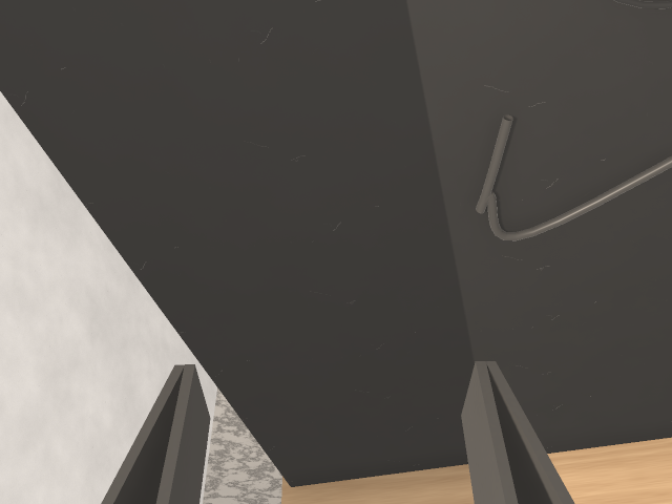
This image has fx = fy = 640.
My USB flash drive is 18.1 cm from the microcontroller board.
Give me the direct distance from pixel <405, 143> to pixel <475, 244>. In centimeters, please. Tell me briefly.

~11.2 cm

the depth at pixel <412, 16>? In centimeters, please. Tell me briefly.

Roughly 35.6 cm from the viewpoint.

